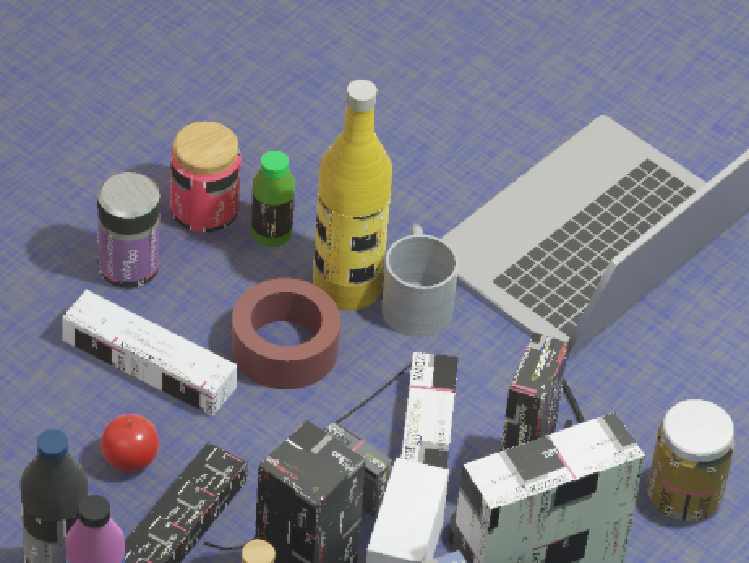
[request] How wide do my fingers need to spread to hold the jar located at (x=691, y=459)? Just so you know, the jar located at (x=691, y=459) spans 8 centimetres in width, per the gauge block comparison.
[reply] 8 centimetres
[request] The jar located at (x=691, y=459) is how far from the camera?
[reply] Depth: 332 centimetres.
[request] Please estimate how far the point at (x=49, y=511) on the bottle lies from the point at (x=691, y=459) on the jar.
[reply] It comes to 69 centimetres.
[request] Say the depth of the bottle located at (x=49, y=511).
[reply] That's 323 centimetres.
